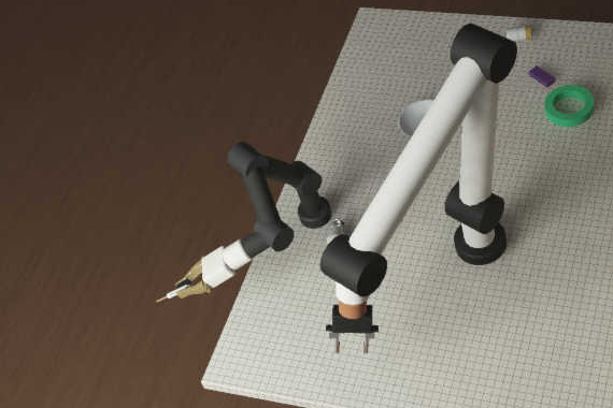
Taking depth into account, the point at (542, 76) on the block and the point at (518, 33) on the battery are 0.5 feet apart.
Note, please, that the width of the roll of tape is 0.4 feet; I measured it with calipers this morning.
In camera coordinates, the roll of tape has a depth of 9.5 feet.
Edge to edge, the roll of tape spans 0.4 feet.
